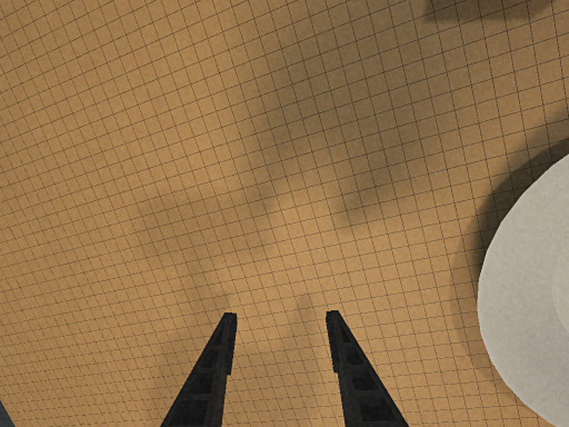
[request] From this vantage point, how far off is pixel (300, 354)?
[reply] 238 mm
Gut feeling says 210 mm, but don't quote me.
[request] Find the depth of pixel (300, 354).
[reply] 238 mm
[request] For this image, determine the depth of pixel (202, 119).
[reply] 208 mm
